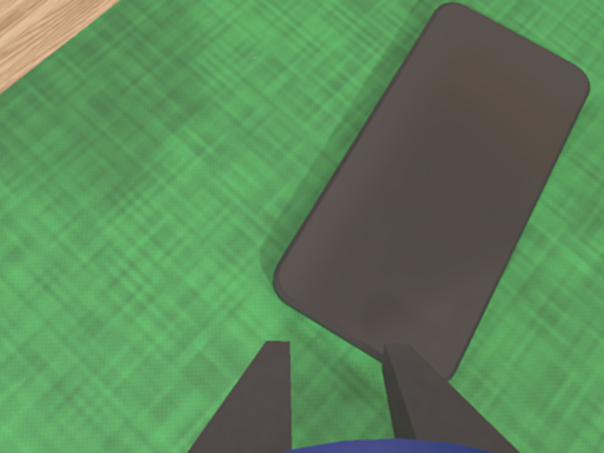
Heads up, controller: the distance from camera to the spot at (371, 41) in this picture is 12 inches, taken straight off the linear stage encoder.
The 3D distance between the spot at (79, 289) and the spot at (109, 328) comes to 1 inch.
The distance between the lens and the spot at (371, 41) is 12 inches.
